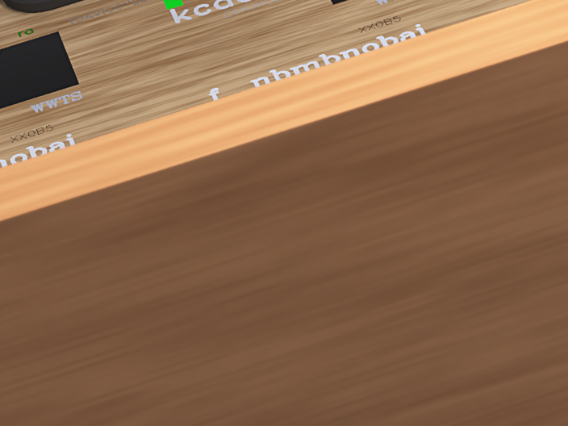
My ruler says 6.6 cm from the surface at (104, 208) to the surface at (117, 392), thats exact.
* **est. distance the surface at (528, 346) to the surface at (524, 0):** 105.8 cm
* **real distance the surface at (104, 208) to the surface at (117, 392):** 6.6 cm
